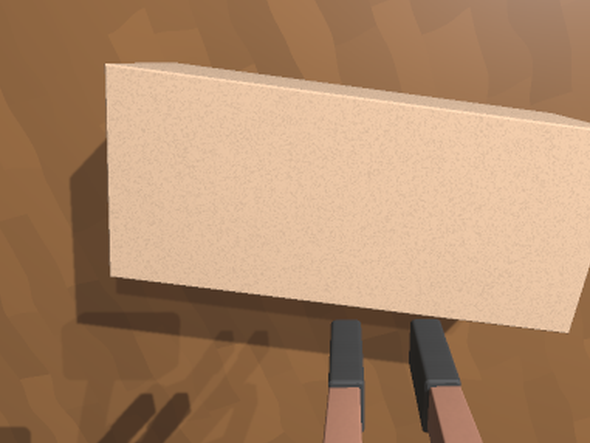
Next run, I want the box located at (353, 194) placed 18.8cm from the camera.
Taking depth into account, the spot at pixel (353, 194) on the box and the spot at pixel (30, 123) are 19.9cm apart.
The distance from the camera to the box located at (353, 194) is 18.6cm.
